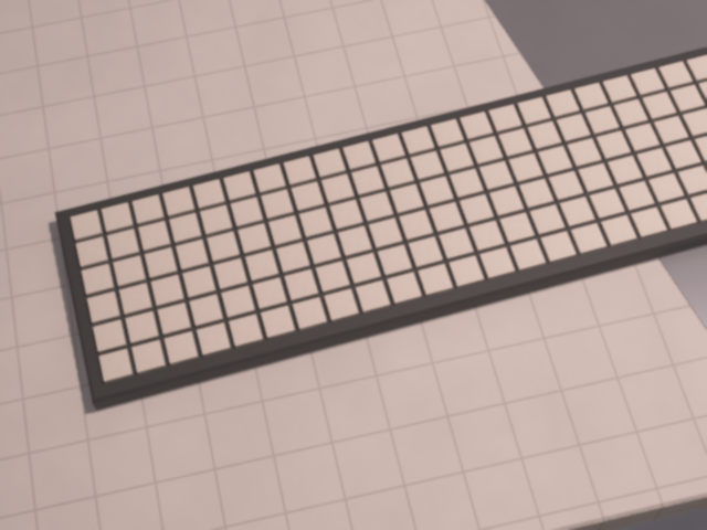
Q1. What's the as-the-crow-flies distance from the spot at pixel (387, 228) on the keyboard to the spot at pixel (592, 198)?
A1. Measured in 3D, the distance from the spot at pixel (387, 228) on the keyboard to the spot at pixel (592, 198) is 125mm.

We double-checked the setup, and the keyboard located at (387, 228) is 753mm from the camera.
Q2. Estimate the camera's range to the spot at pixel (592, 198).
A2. The distance between the lens and the spot at pixel (592, 198) is 759mm.

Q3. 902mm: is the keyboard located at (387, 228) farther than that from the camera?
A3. no

